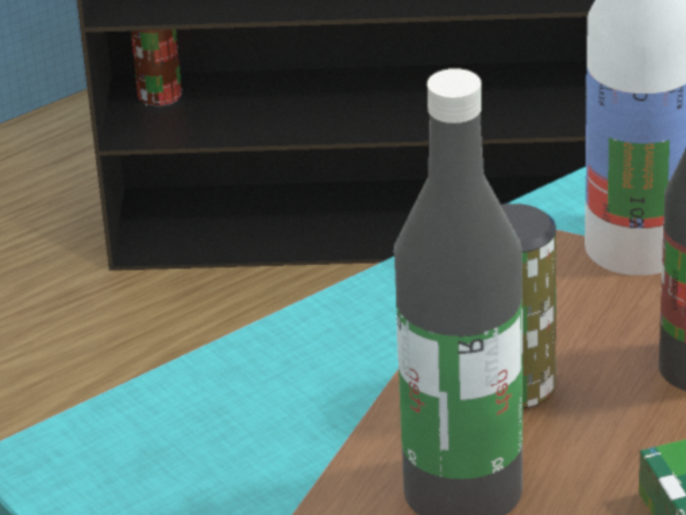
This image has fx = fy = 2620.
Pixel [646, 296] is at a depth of 6 feet.
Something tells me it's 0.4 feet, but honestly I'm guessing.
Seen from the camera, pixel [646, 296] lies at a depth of 6 feet.
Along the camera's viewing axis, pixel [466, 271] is 5 feet out.
